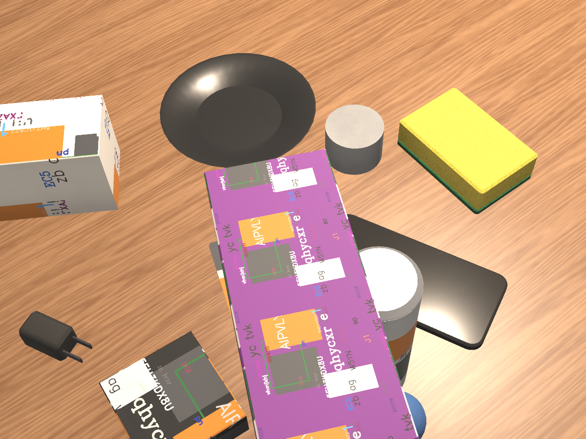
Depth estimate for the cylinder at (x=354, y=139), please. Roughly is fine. ~69 centimeters
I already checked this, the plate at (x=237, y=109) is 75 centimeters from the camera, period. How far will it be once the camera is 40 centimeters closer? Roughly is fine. 35 centimeters
